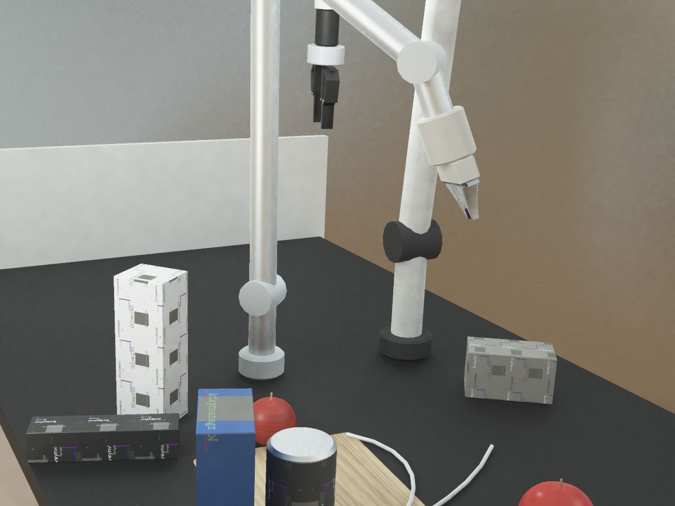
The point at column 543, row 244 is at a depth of 352.9 cm.
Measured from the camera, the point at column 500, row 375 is 135.5 cm away.
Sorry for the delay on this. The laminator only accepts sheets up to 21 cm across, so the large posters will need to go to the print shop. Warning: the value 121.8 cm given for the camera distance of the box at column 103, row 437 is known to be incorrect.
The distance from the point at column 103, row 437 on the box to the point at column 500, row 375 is 56.9 cm.
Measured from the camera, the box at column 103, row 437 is 113.4 cm away.
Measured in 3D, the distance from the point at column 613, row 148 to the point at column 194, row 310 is 208.6 cm.
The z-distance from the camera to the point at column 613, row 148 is 329.8 cm.
